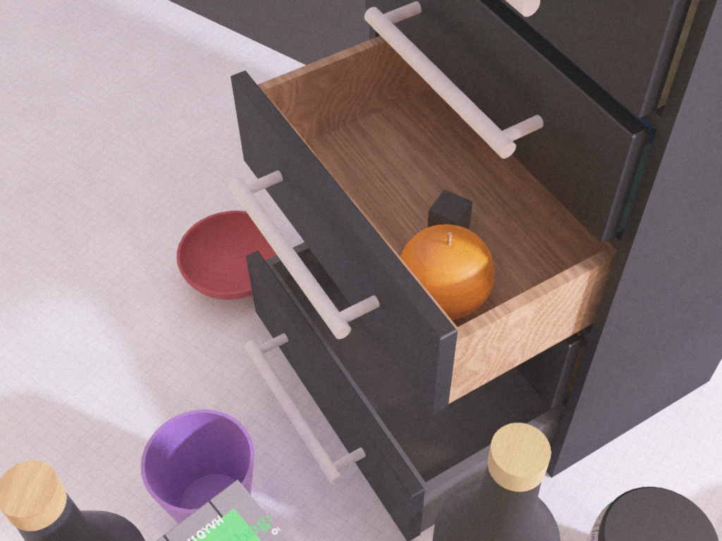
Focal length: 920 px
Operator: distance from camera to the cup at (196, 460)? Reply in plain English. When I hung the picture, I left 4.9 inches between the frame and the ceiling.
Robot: The cup at (196, 460) sits about 29.9 inches away.
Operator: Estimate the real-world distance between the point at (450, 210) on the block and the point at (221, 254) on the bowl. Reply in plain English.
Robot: approx 13.6 inches
